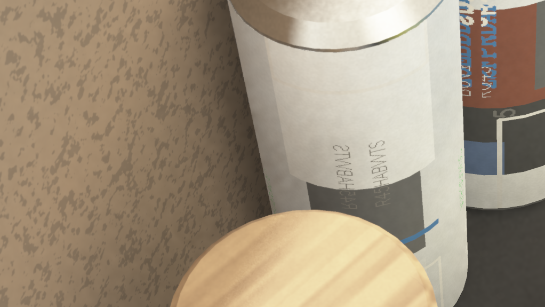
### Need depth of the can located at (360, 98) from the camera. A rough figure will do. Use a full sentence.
Along the camera's viewing axis, the can located at (360, 98) is 33 cm out.

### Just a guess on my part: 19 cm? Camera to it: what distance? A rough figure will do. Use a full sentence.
The distance between the lens and the can located at (360, 98) is 33 cm.

